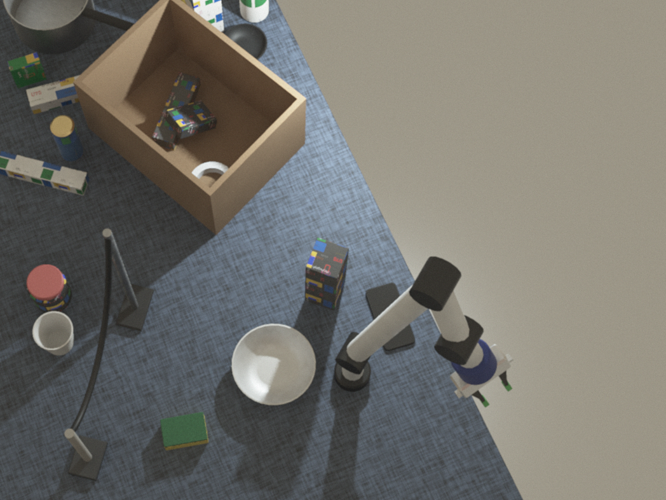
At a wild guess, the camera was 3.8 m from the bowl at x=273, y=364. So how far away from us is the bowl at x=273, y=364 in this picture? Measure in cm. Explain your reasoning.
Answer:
True span ≈ 17.6 cm
Edges: (232, 364), (315, 364)
Span in the image = 315 - 232 = 83 px
Focal length ≈ 1250 px
Depth = focal length · true span / span in the image = 1250 · 17.6 / 83 = 265.1 cm
